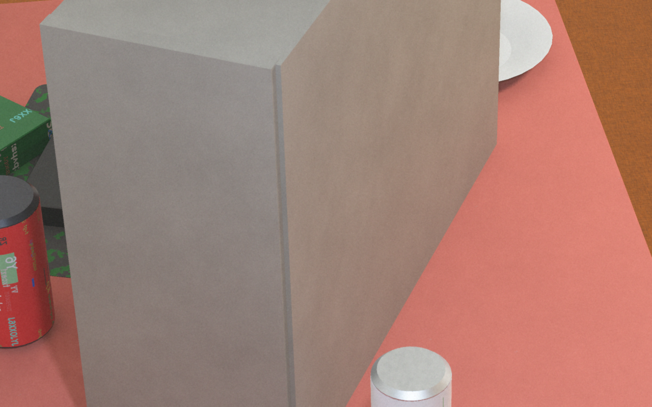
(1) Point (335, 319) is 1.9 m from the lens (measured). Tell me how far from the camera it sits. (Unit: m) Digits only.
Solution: 1.9
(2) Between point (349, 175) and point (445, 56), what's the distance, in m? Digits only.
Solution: 0.3
